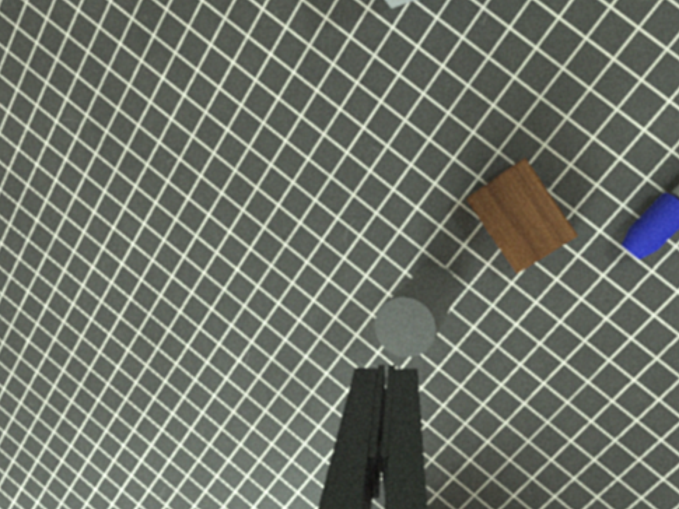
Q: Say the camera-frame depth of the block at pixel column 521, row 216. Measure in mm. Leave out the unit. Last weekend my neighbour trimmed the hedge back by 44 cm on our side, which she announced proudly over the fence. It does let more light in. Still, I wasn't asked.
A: 173
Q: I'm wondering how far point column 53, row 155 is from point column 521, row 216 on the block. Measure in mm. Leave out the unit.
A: 229
